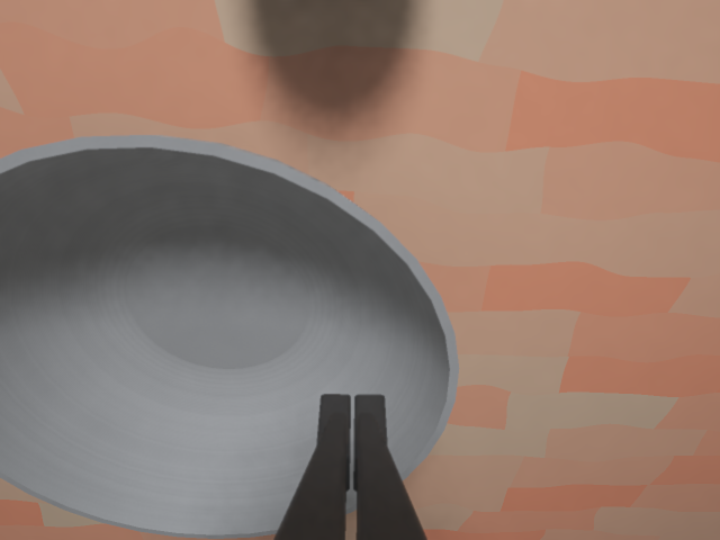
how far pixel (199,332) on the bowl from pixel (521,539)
About 24.5 centimeters.
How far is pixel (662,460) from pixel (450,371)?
About 19.2 centimeters apart.
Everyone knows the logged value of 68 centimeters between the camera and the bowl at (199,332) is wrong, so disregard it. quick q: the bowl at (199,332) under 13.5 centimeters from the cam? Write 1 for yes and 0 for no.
0
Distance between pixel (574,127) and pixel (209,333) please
About 15.9 centimeters, straight-line.
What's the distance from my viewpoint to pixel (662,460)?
28.2 centimeters or so.
